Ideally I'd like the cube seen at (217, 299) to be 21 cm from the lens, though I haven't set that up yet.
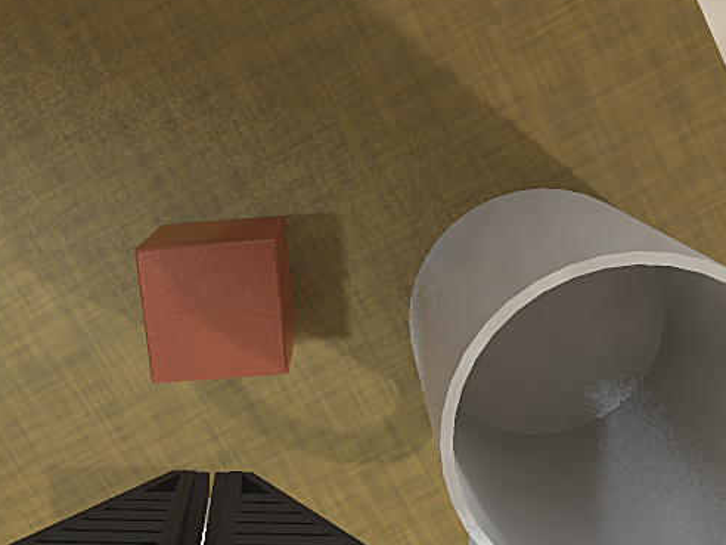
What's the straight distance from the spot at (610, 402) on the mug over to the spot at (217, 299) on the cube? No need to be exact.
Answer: A straight line from the spot at (610, 402) on the mug to the spot at (217, 299) on the cube would be 14 cm long.
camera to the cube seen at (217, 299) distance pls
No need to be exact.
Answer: The scene depth at the cube seen at (217, 299) is 26 cm.
